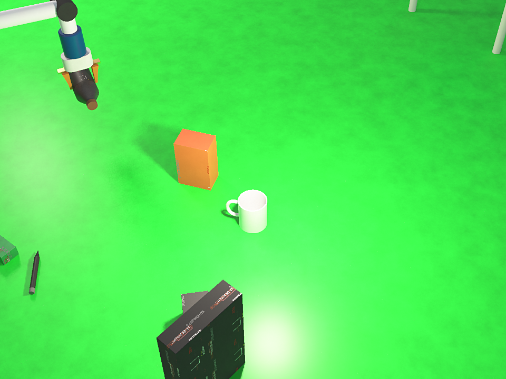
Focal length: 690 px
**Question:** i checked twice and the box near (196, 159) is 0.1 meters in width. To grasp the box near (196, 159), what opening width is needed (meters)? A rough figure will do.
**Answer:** 0.1 meters

